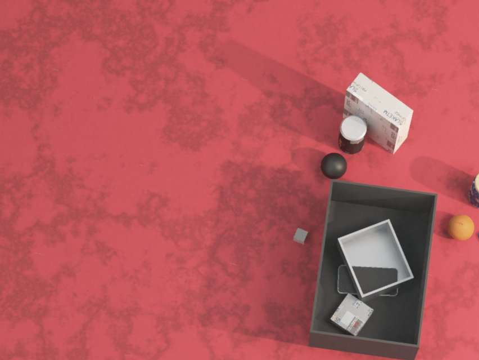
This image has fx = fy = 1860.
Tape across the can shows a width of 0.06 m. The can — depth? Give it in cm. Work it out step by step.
Real size ≈ 6.0 cm, as given
Opposite edges: (339, 132), (365, 136)
Size in the image = √((365 - 339)² + (136 - 132)²) = 26 px
Depth = focal length · real size / size in the image = 1860 · 6.0 / 26 = 429.2 cm
